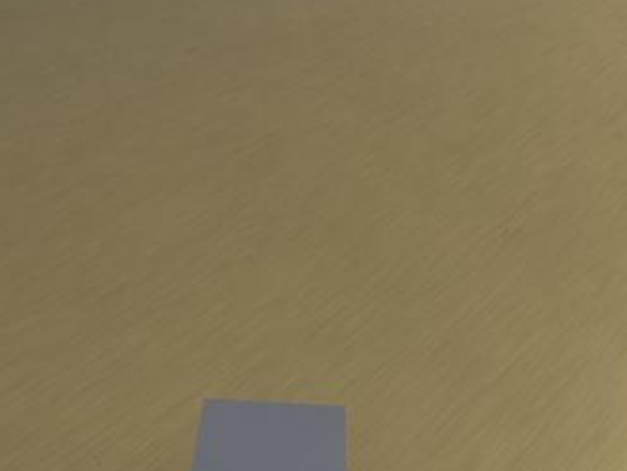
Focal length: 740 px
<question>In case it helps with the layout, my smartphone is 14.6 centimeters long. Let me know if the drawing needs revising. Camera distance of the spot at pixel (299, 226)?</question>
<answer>Approx. 29.8 centimeters.</answer>
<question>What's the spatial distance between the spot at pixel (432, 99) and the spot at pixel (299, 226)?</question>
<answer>Approx. 12.2 centimeters.</answer>
